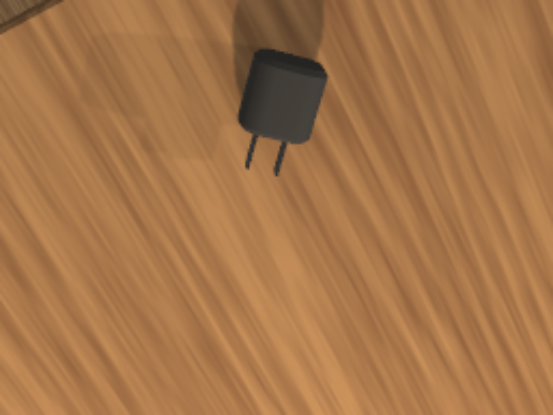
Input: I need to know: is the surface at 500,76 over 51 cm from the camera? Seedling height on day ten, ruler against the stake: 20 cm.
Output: No
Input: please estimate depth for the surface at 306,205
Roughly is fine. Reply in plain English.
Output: Around 40 cm.
